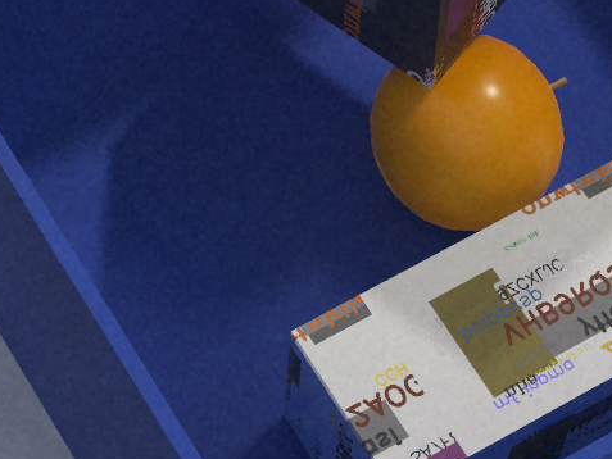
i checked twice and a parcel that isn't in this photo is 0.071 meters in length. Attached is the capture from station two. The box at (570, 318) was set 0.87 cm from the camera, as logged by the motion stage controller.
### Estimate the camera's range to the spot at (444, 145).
0.907 meters

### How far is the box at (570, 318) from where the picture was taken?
That 0.87 cm doesn't fit this picture. I'd estimate 0.87 meters.

